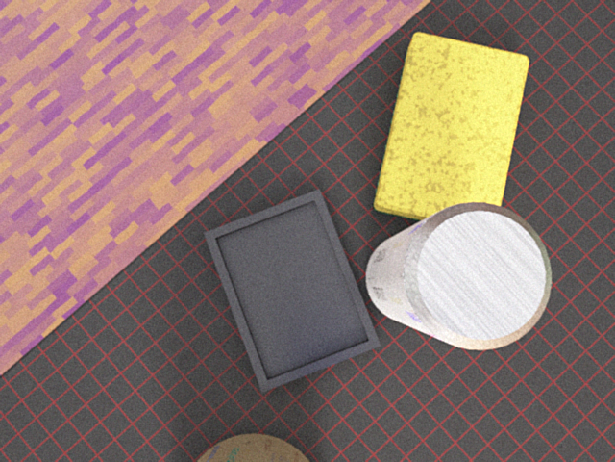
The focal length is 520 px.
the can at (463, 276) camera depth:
184 millimetres.
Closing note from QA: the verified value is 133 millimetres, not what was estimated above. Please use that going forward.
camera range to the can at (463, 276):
133 millimetres.
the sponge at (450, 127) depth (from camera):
218 millimetres.
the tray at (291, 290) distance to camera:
227 millimetres.
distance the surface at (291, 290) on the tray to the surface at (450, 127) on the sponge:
96 millimetres.
